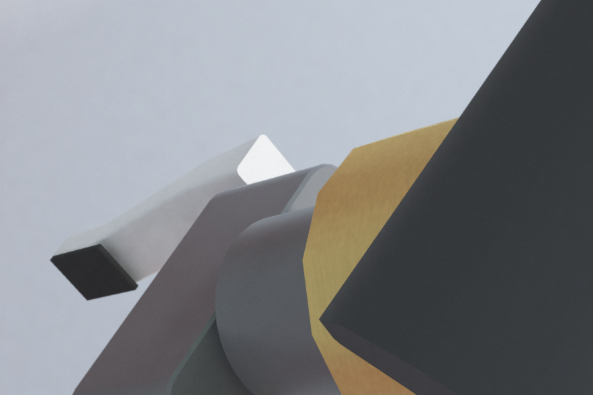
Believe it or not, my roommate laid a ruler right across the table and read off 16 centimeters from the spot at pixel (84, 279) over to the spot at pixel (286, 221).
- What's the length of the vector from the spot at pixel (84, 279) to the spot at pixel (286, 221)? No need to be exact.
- Straight line: 16 centimeters.
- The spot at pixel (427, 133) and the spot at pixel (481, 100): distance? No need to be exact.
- 3 centimeters
